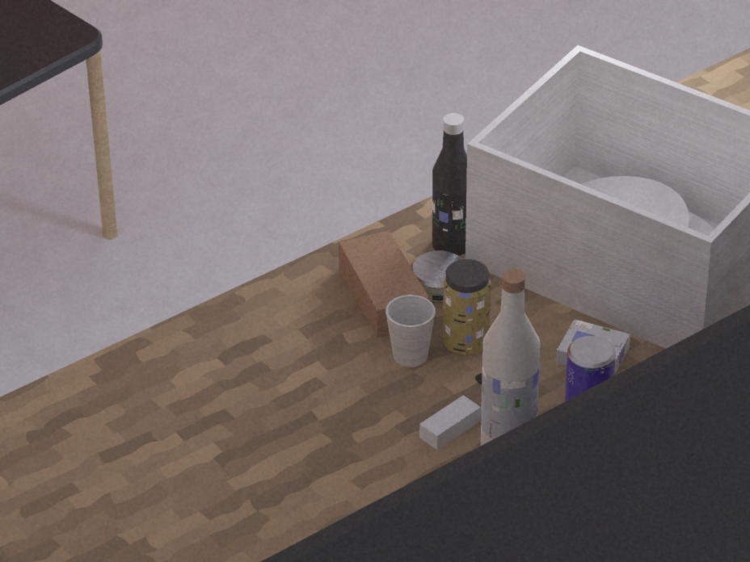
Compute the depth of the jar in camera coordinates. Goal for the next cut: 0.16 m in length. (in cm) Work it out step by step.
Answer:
True size ≈ 14.0 cm
Opposite edges: (466, 259), (466, 354)
Size in the image = 354 − 259 = 95 px
Focal length ≈ 2660 px
Depth = focal length × true size / size in the image = 2660 × 14.0 / 95 = 392.0 cm
